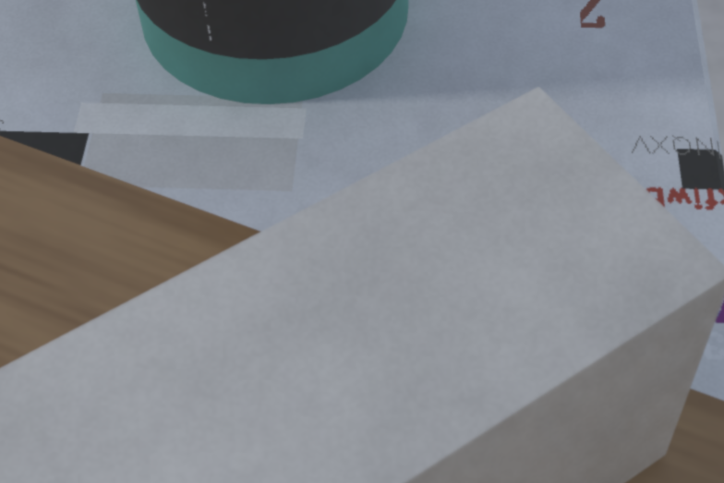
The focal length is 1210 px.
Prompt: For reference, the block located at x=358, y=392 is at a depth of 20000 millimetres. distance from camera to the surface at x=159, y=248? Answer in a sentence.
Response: I'd estimate 265 millimetres.

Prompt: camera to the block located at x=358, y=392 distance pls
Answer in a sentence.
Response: I think there's been a mix-up: it looks like 173 millimetres, not 20000 millimetres.

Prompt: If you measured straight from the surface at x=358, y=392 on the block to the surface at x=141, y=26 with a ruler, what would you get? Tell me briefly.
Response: Around 157 millimetres, point to point.

